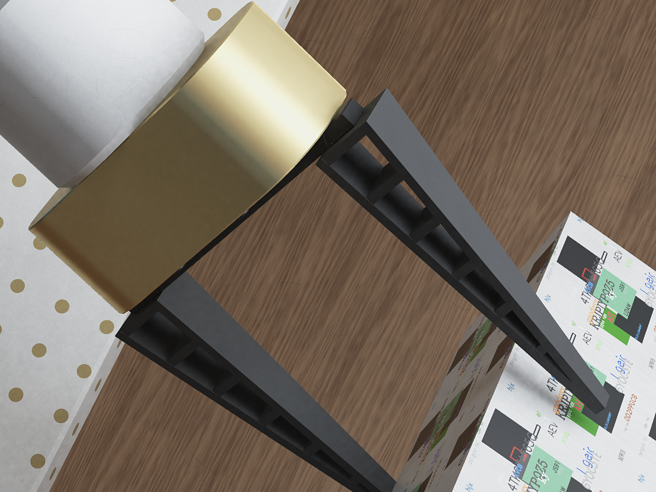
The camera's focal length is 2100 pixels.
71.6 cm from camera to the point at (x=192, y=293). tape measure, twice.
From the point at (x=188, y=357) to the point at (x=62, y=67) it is 13 cm.
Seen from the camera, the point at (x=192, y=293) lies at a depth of 71.6 cm.
